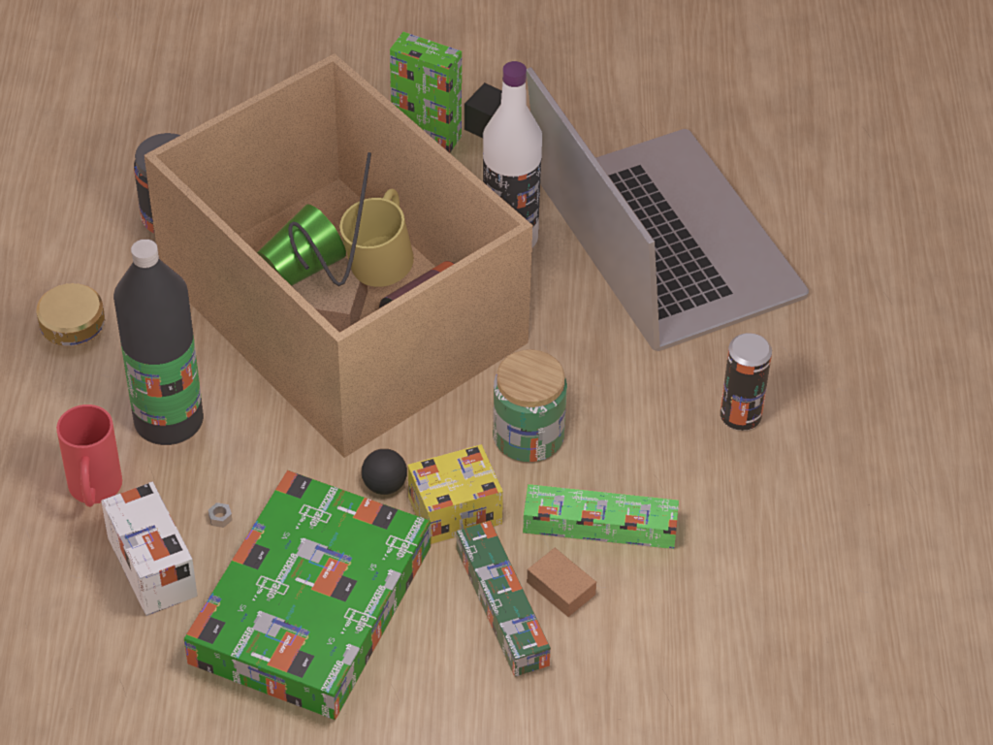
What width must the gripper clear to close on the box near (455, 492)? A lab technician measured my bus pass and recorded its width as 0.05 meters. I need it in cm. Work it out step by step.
Depth: about 286.0 cm
Edge pixels: (413, 506), (497, 482)
Size in pixels = sqrt((497 - 413)^2 + (506 - 482)^2) = 87 px
Focal length: about 2380 px
Actual size = depth * size in pixels / focal length = 286.0 * 87 / 2380 = 10.5 cm
